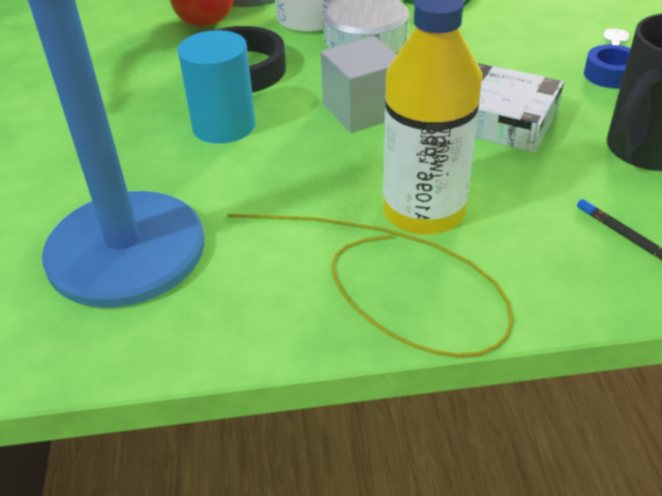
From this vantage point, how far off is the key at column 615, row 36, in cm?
74.7 centimeters.

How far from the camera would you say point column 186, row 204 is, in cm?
56.2 centimeters.

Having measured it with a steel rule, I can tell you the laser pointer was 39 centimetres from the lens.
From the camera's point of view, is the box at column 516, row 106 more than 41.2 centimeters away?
Yes.

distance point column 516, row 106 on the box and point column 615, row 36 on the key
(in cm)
20.9 centimeters.

